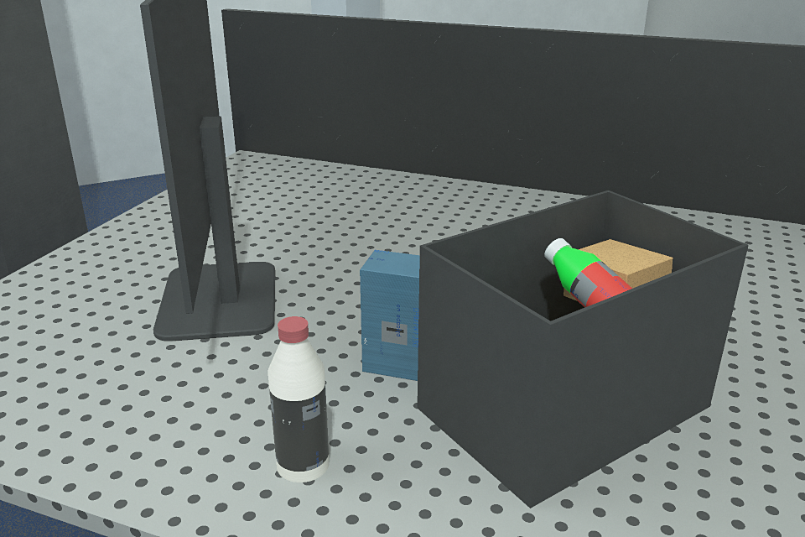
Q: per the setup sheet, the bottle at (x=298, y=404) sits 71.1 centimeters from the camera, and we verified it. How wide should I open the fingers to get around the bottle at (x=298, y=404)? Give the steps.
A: Distance from the camera = 71.1 cm (given)
Edge pixels: (271, 401), (325, 397)
Size in the image = sqrt((325 - 271)^2 + (401 - 397)^2) = 54 px
Focal length: about 740 px
True size = distance from the camera * size in the image / focal length = 71.1 * 54 / 740 = 5.2 cm
